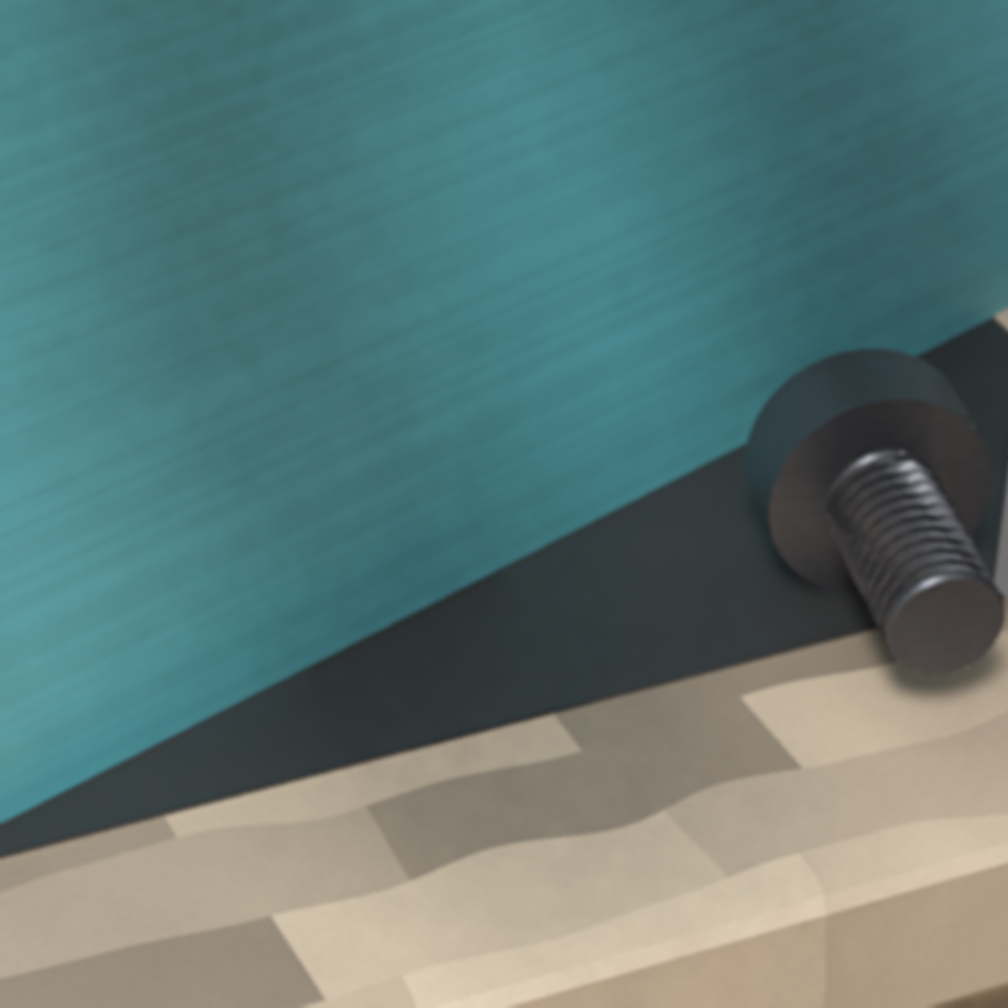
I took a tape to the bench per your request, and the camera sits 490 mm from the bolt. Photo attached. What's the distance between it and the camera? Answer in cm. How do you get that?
Distance from the camera ≈ 49.0 cm (as stated)
No estimate is needed, so the answer is 49.0 cm.
